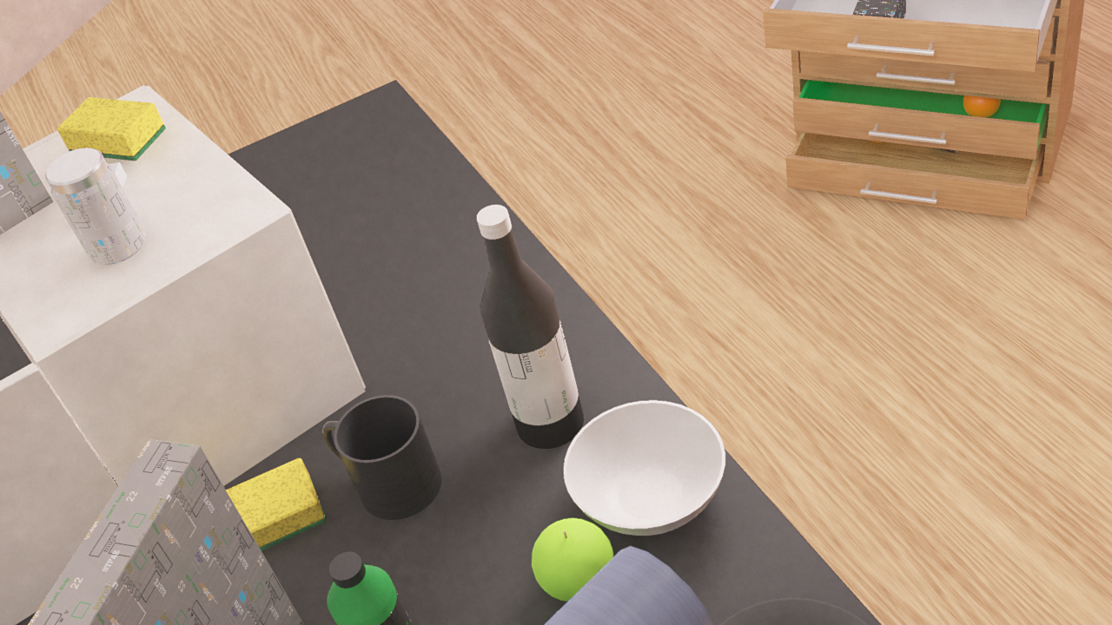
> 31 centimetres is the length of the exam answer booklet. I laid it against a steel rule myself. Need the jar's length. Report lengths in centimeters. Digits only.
12
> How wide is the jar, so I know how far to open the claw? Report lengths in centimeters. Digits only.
6
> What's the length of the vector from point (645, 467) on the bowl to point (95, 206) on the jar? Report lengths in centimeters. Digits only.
61
